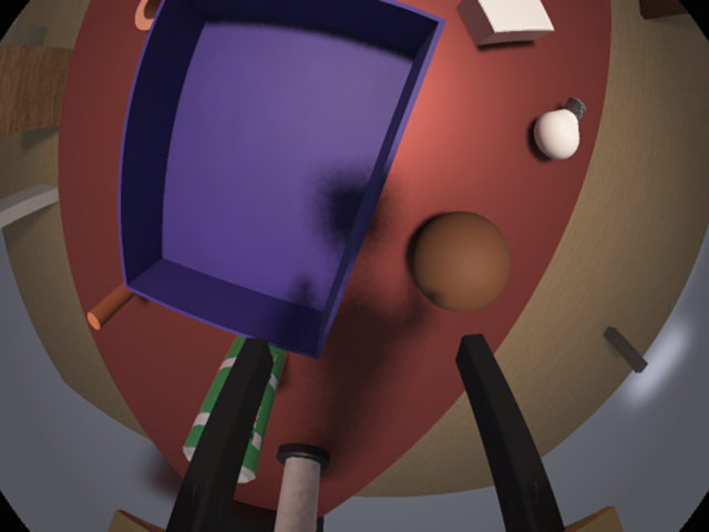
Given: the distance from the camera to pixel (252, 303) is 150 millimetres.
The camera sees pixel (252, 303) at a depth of 150 millimetres.
